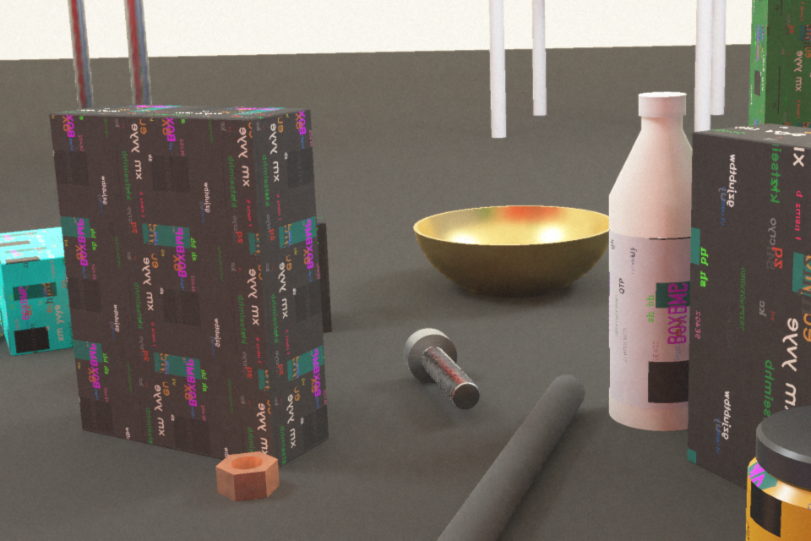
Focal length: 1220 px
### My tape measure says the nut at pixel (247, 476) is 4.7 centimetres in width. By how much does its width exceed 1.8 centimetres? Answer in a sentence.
That comes to 2.9 centimetres.

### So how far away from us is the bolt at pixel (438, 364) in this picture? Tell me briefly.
112.7 centimetres from the camera.

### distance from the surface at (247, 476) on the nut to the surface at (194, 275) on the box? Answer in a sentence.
It comes to 17 centimetres.

